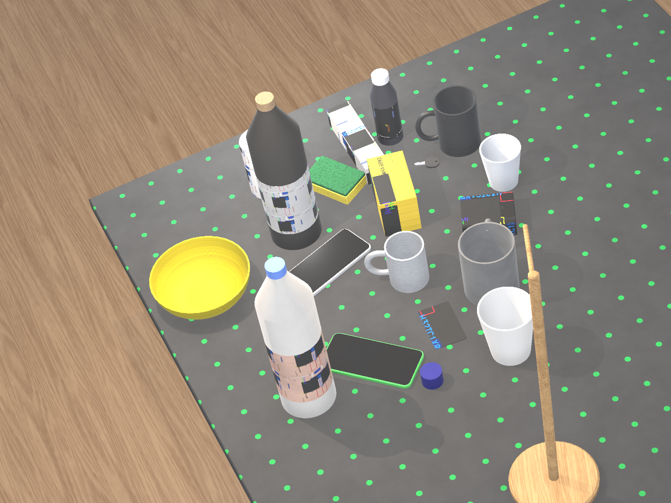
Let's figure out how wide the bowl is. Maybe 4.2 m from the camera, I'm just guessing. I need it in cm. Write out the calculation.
Distance from the camera ~ 296.6 cm
Opposite edges: (149, 277), (249, 277)
Span in the image = 249 - 149 = 100 px
Focal length ~ 1790 px
True span = distance from the camera * span in the image / focal length = 296.6 * 100 / 1790 = 16.6 cm
